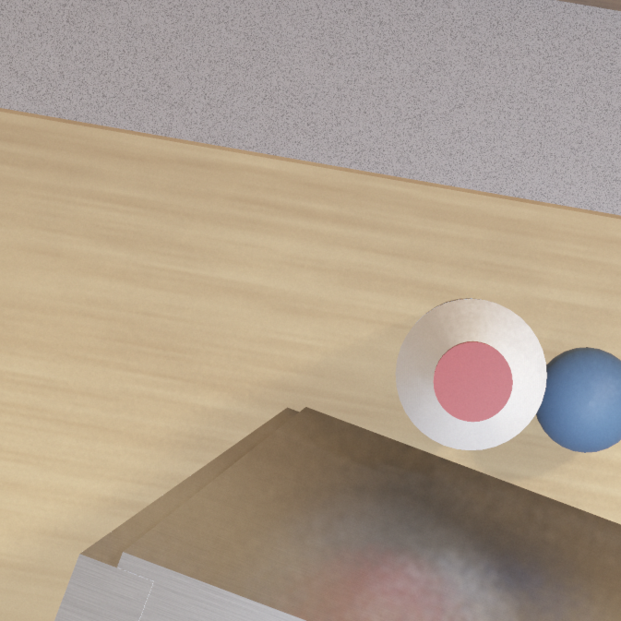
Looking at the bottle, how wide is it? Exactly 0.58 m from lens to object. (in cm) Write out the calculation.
Distance ≈ 58.0 cm (from the question)
Endpoints: (404, 341), (538, 408)
Span in pixels = √((538 - 404)² + (408 - 341)²) = 150 px
Focal length ≈ 1440 px
Real span = distance × span in pixels / focal length = 58.0 × 150 / 1440 = 6.0 cm
